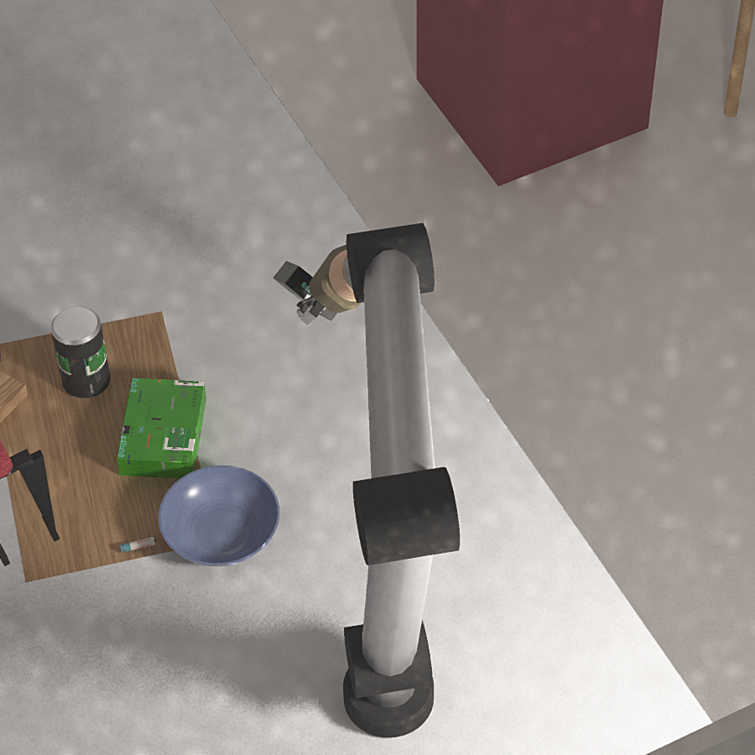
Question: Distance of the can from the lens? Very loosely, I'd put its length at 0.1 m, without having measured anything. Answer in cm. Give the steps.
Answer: Actual span: about 13.0 cm
Opposite edges: (72, 307), (89, 397)
Span in the image = sqrt((89 - 72)^2 + (397 - 307)^2) = 92 px
Focal length: about 2120 px
Depth = focal length * actual span / span in the image = 2120 * 13.0 / 92 = 299.6 cm
